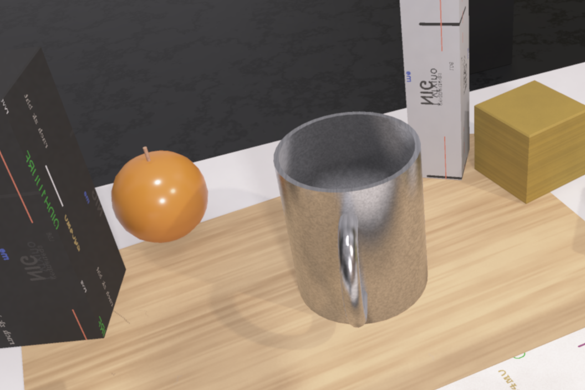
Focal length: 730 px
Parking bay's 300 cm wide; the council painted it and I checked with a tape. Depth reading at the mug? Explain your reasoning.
Real size ≈ 7.8 cm
Edges: (288, 232), (424, 205)
Size in the image = √((424 - 288)² + (232 - 205)²) = 139 px
Depth = focal length · real size / size in the image = 730 · 7.8 / 139 = 41.0 cm
